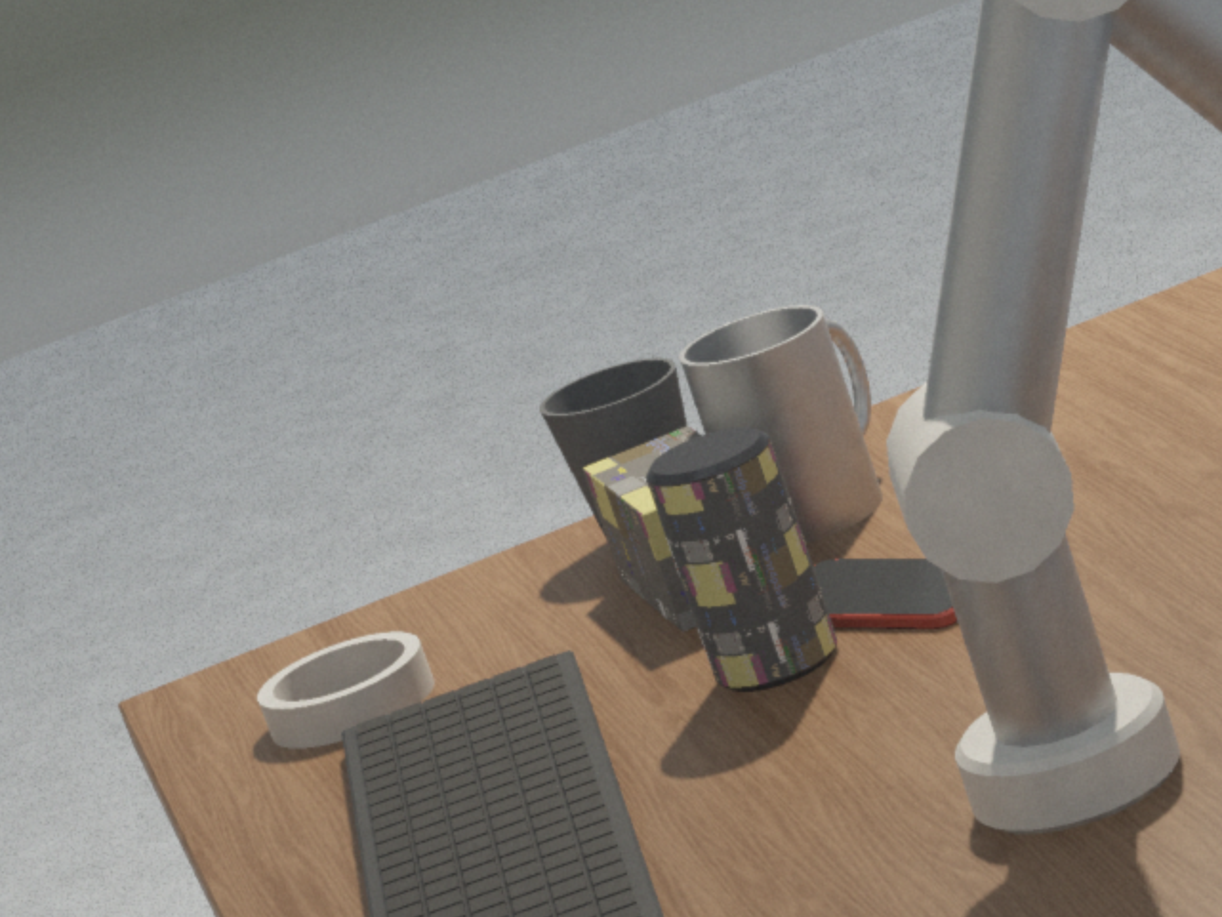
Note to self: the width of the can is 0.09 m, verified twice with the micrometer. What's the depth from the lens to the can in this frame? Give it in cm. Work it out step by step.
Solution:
Real span ≈ 9.0 cm, as given
Edges: (682, 580), (803, 539)
Span in the image = √((803 − 682)² + (580 − 539)²) = 128 px
Focal length ≈ 4290 px
Depth = focal length × real span ÷ span in the image = 4290 × 9.0 ÷ 128 = 301.6 cm
